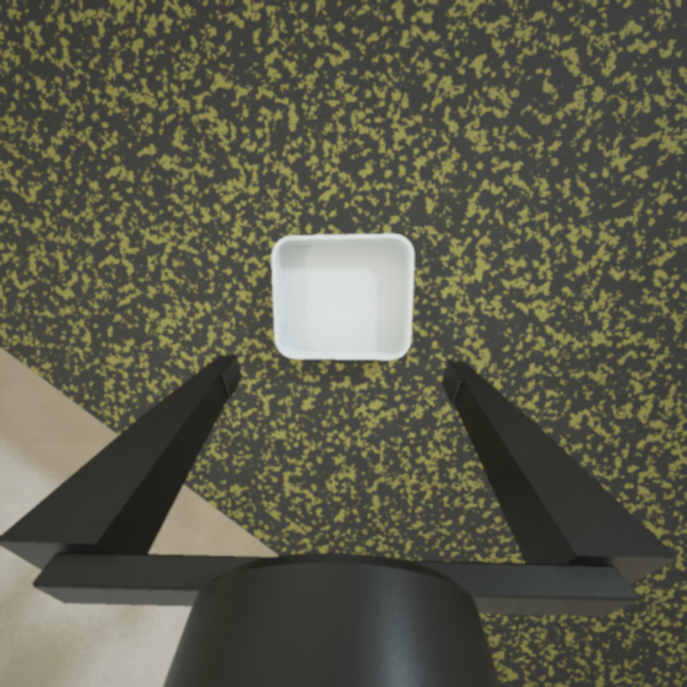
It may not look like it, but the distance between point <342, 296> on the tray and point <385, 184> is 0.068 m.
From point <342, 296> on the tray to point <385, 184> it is 0.068 m.
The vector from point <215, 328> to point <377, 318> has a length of 0.105 m.
